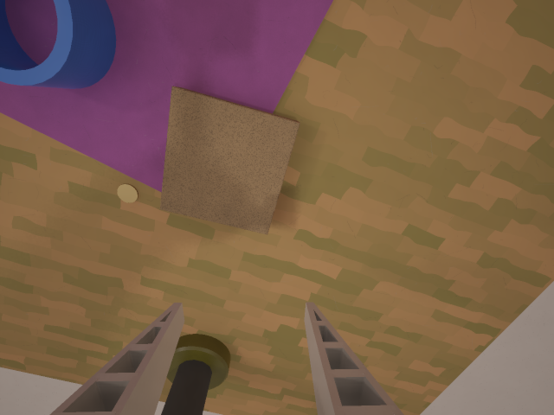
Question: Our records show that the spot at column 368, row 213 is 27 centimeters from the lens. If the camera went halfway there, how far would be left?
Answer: 13.5 centimeters

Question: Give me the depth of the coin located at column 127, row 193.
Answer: approx. 25.8 centimeters

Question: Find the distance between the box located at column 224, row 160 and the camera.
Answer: approx. 22 centimeters

